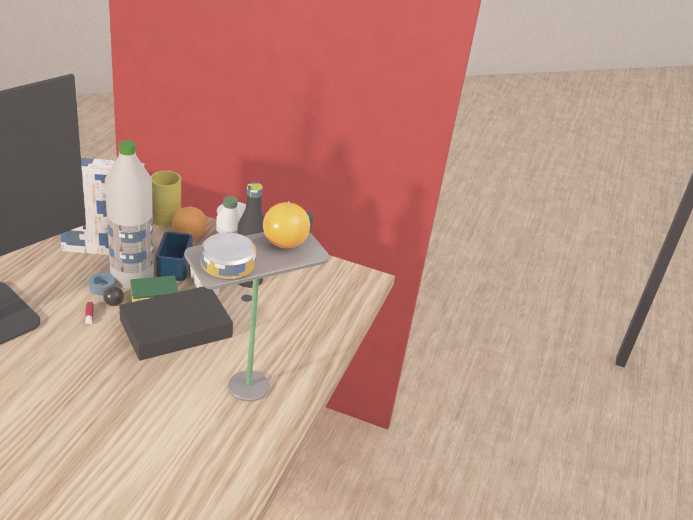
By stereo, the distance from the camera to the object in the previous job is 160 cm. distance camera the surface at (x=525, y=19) 473 cm.
